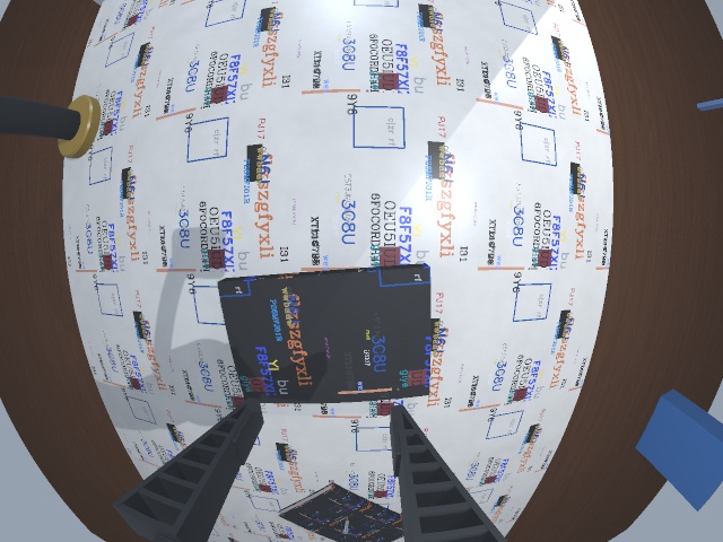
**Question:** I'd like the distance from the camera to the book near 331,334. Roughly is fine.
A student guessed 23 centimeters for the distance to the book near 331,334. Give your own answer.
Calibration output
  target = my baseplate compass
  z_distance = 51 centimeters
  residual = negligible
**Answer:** 27 centimeters.

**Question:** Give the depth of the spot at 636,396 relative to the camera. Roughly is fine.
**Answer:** 115 centimeters.

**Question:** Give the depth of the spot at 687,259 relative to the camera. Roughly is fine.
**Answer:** 98 centimeters.

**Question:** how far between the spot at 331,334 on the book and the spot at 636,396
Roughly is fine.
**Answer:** 217 centimeters.

